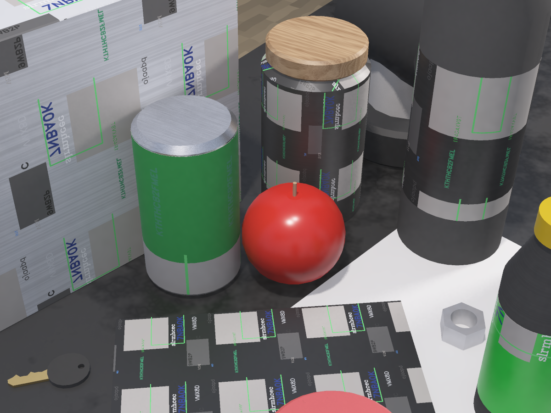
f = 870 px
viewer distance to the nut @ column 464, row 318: 22.2in.
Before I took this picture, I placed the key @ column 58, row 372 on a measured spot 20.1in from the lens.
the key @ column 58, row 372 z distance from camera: 20.1in.
